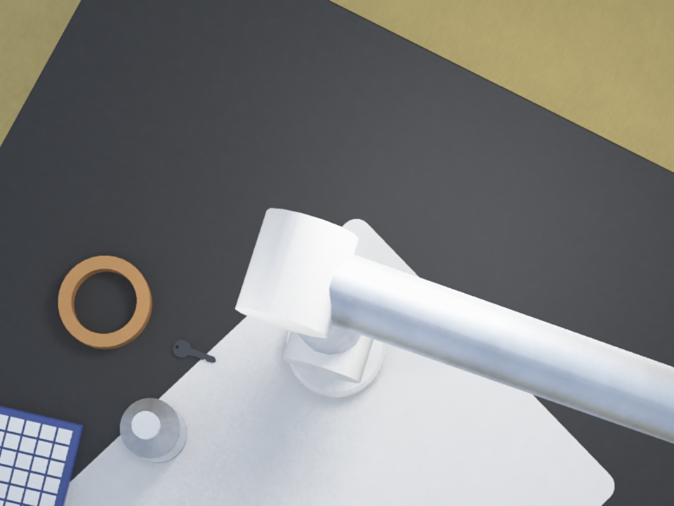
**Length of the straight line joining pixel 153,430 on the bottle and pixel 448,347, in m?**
About 0.5 m, straight-line.

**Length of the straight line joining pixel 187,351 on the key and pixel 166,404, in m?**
About 0.13 m apart.

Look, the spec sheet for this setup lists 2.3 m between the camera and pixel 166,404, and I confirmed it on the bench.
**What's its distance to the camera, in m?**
2.3 m.

